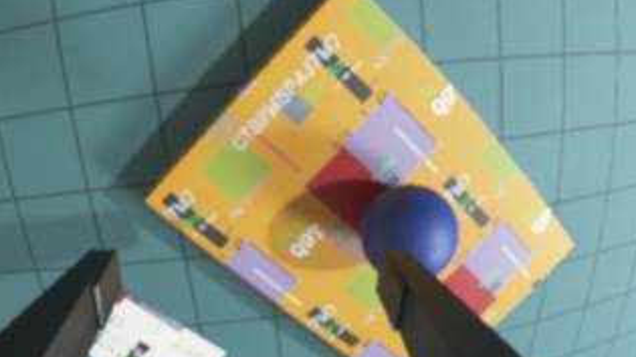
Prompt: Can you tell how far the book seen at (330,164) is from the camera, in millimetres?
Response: Approximately 210 millimeters

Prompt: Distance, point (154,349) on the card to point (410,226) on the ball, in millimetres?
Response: Approximately 164 millimeters

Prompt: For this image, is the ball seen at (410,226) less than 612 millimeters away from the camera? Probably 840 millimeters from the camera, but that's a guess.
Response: Yes

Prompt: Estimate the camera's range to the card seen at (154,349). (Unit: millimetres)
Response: Approximately 251 millimeters

